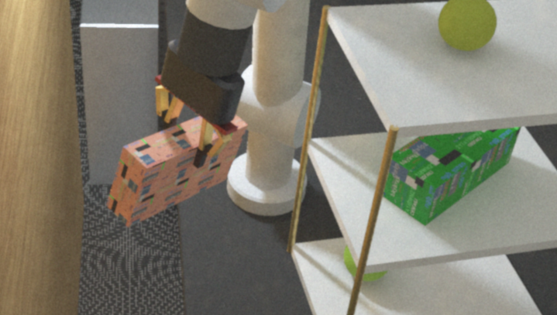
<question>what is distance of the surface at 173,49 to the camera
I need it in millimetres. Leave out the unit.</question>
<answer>937</answer>
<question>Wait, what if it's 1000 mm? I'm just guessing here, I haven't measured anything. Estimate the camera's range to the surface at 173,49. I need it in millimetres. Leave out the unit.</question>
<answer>937</answer>
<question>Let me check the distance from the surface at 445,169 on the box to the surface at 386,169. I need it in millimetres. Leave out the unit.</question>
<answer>176</answer>
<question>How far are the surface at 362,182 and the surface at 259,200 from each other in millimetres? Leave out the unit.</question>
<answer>272</answer>
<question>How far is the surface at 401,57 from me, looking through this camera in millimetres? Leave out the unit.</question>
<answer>952</answer>
